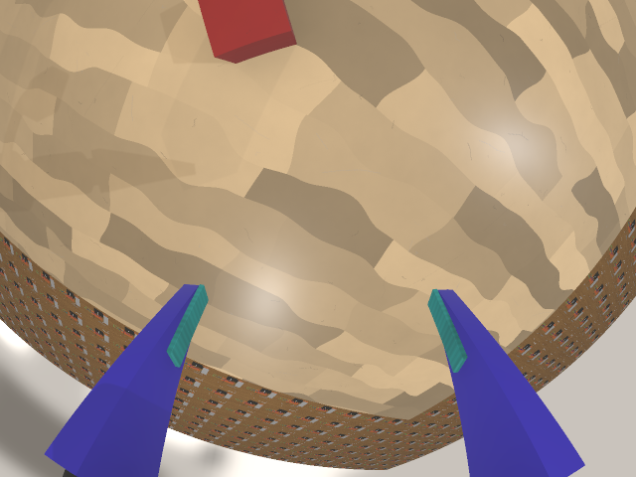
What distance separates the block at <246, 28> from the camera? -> ~5.1 inches
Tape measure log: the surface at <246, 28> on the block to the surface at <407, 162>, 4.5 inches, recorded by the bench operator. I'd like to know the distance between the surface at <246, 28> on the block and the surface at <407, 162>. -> 4.5 inches
